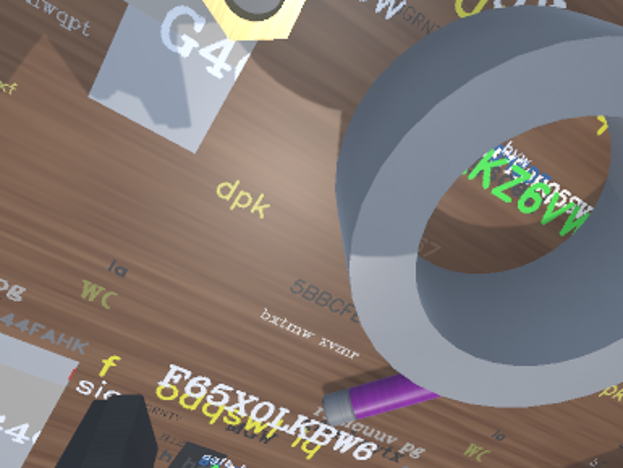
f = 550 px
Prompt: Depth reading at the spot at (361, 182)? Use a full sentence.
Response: The camera sees the spot at (361, 182) at a depth of 13.6 cm.

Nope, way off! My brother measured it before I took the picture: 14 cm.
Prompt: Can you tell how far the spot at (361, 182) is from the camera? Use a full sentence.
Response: The spot at (361, 182) sits 14 cm from the camera.

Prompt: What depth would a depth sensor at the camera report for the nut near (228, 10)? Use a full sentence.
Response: Measured from the camera, the nut near (228, 10) is 14.3 cm away.

